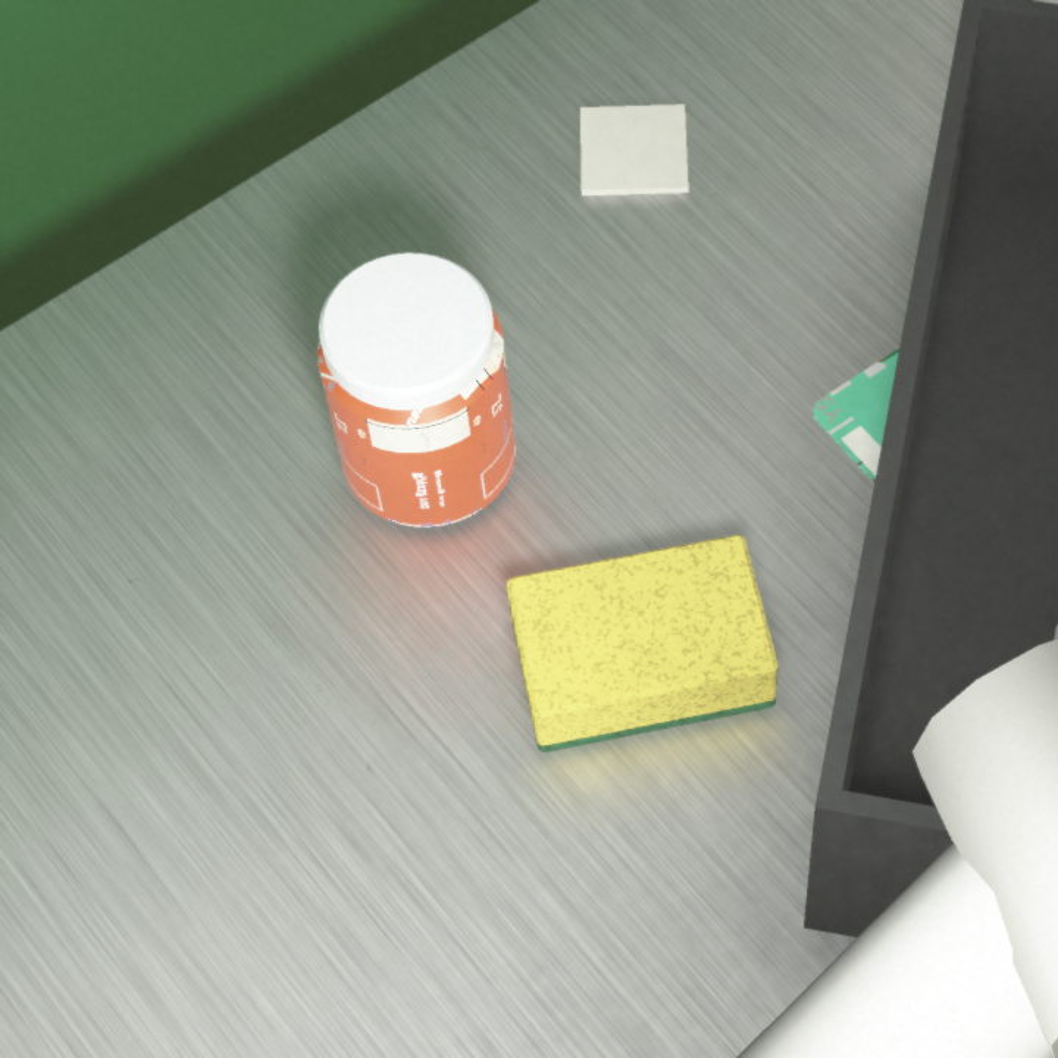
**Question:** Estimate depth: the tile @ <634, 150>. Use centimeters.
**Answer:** 121

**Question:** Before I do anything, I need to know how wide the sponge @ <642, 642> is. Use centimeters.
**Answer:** 7

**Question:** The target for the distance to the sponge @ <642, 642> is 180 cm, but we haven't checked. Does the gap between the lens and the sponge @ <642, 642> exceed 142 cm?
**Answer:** Nope.

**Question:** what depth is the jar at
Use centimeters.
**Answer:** 101

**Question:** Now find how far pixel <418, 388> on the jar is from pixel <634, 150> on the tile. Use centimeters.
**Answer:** 25

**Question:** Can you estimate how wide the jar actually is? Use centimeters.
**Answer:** 7

